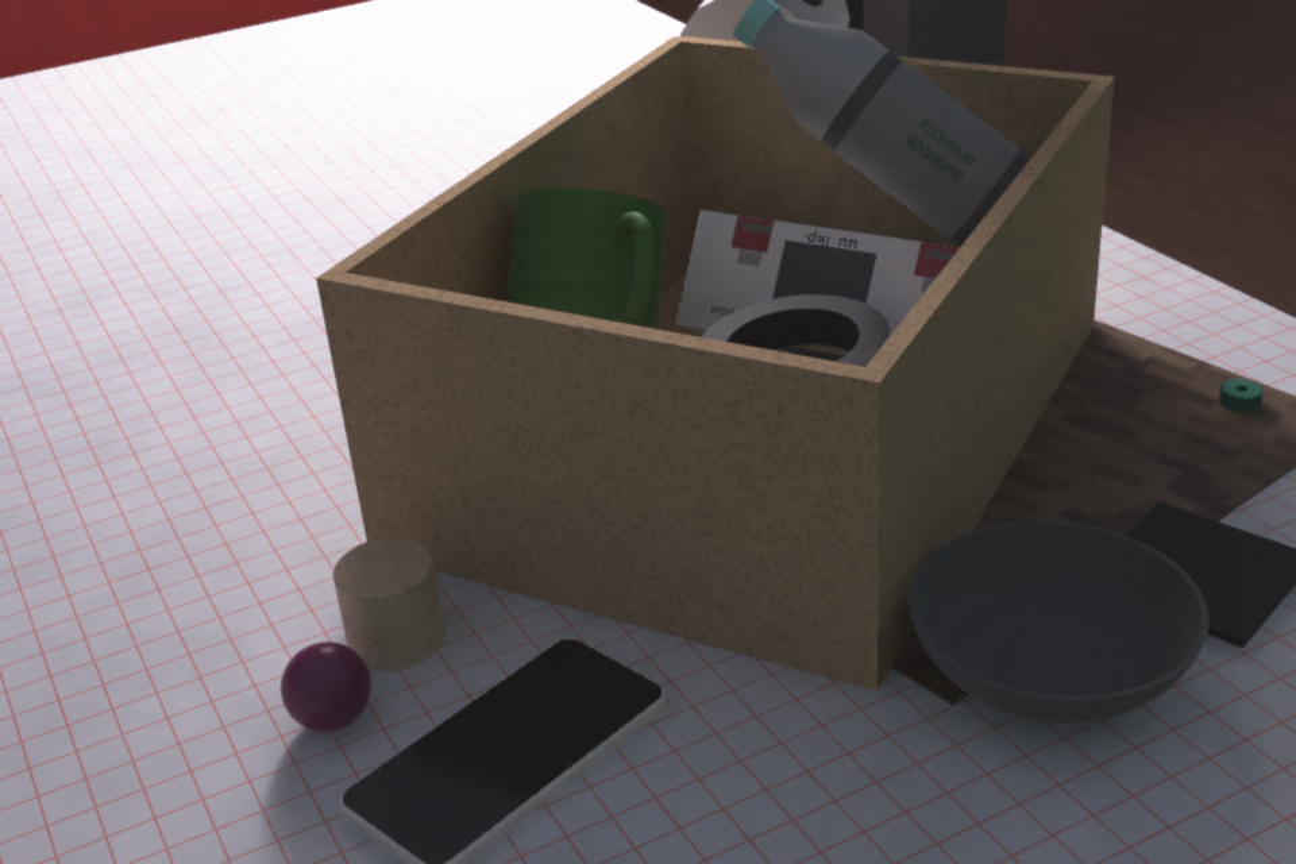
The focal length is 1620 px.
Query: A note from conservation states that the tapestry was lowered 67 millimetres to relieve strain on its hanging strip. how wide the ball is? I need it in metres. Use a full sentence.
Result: Width-wise, the ball comes in at 0.041 m.
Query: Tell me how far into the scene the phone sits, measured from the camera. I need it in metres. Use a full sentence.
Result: The phone is at a depth of 0.745 m.
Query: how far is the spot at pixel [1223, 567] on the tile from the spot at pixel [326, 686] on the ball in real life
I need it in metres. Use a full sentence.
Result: The Euclidean distance from the spot at pixel [326, 686] on the ball to the spot at pixel [1223, 567] on the tile measures 0.454 m.
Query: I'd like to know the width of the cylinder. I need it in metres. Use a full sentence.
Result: Width-wise, the cylinder comes in at 0.05 m.
